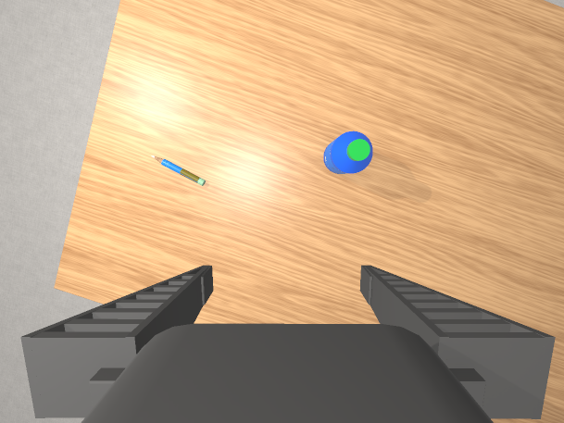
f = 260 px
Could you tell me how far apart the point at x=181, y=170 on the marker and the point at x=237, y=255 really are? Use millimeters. 201 mm
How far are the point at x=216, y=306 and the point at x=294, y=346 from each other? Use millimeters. 535 mm
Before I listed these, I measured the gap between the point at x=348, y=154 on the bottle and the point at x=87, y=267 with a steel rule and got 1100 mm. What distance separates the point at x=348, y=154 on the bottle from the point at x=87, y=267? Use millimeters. 1100 mm
